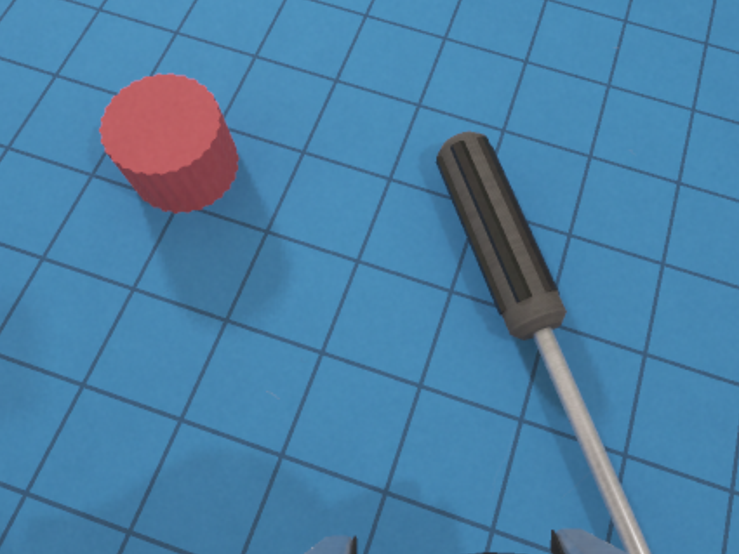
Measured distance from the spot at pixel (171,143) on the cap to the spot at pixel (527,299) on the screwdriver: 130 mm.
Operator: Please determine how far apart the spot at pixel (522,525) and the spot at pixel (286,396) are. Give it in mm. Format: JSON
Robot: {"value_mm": 87}
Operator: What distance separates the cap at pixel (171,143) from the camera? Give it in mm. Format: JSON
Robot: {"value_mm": 231}
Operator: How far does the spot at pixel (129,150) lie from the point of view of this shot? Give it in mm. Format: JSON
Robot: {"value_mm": 231}
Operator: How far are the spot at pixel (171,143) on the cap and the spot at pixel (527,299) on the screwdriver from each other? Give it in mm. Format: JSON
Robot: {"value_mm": 130}
